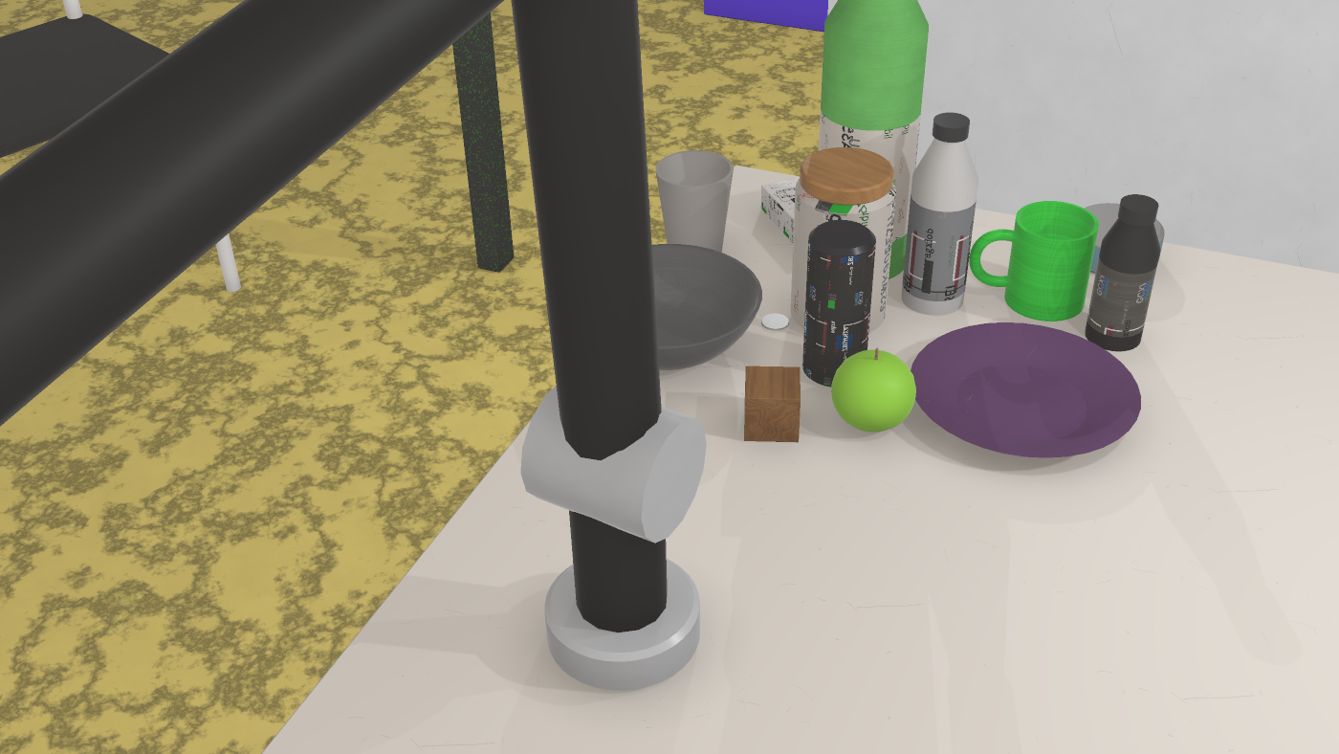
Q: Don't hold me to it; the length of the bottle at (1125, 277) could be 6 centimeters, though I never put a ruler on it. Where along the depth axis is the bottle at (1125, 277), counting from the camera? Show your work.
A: Physical size: about 13.6 cm
Edge pixels: (1109, 349), (1141, 196)
Size in pixels = sqrt((1141 - 1109)^2 + (349 - 196)^2) = 156 px
Focal length: about 1420 px
Distance = focal length * physical size / size in pixels = 1420 * 13.6 / 156 = 123.8 cm
